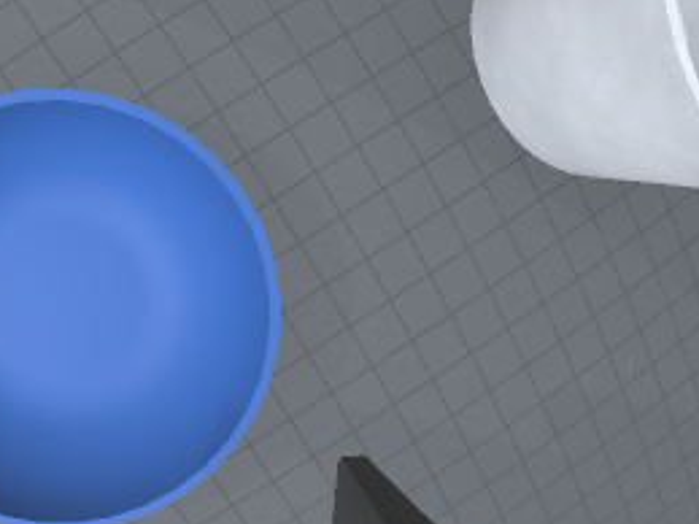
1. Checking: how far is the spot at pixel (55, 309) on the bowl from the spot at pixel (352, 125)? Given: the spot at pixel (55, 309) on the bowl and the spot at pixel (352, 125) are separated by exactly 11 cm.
11 cm
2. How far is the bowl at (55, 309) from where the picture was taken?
About 23 cm
